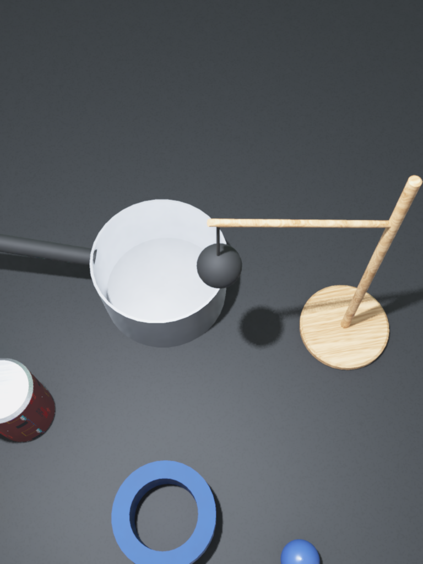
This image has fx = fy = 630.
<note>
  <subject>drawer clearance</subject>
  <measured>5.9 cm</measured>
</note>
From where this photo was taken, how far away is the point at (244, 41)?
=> Approximately 105.4 cm
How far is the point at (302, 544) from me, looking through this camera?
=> Approximately 69.3 cm
